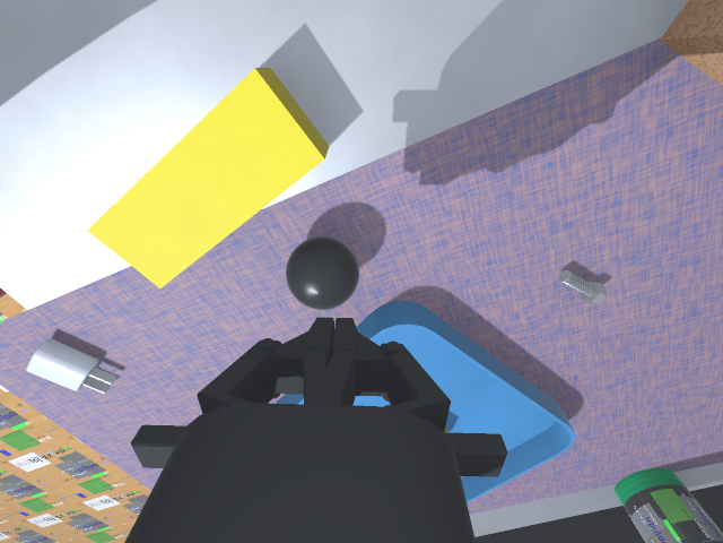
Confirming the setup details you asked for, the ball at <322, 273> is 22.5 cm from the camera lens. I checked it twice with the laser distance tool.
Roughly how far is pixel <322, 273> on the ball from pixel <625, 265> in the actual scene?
25.4 cm
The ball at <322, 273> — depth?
22.5 cm
